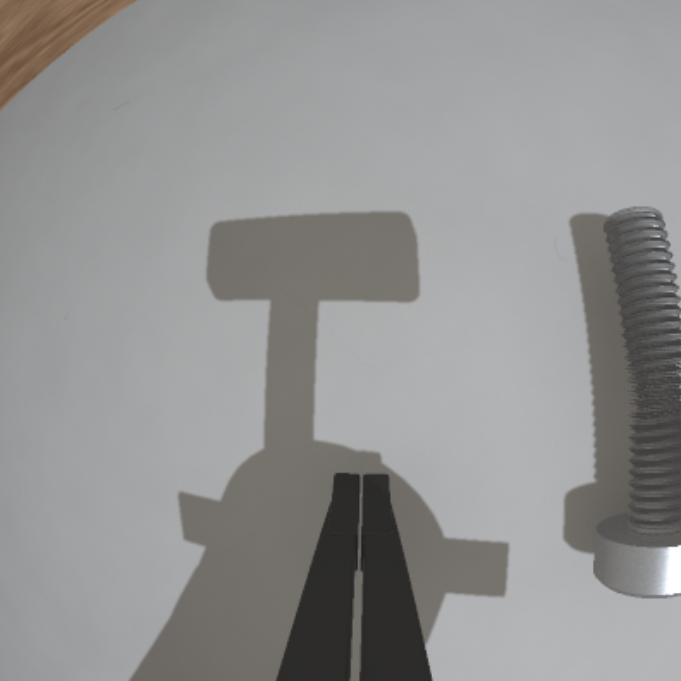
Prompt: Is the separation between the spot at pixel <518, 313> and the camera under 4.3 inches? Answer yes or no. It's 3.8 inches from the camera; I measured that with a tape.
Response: yes

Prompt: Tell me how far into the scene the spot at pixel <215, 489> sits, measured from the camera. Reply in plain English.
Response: It's 4.4 inches away.

